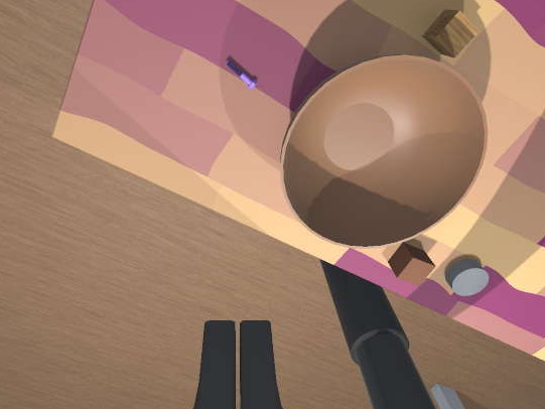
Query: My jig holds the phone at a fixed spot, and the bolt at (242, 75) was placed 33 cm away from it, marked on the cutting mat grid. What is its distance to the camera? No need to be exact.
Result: 33 cm
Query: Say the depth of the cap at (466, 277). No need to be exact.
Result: 44 cm
